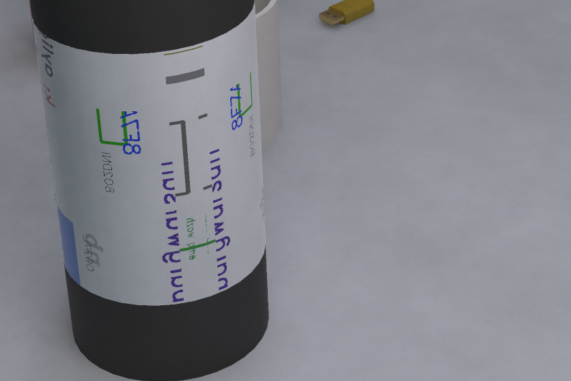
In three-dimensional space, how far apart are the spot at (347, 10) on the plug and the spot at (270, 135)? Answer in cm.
Just about 15.2 cm.

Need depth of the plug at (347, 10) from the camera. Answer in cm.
Somewhere near 92.2 cm.

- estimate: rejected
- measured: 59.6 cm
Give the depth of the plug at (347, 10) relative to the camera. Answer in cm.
Using the given value, 59.6 cm.

